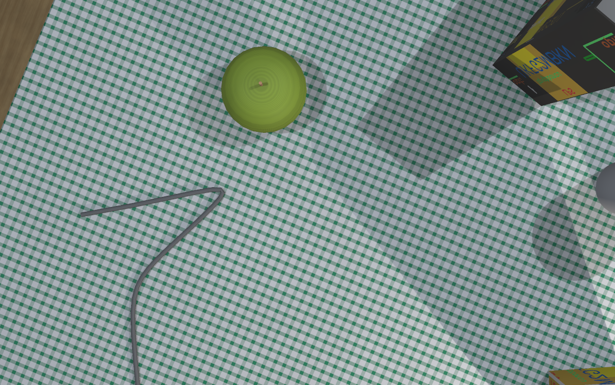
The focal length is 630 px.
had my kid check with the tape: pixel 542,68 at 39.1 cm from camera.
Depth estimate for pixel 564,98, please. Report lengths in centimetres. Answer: Depth: 40.7 cm.
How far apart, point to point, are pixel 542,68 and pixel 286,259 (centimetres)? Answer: Straight line: 21.4 cm.
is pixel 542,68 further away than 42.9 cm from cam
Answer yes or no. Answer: no
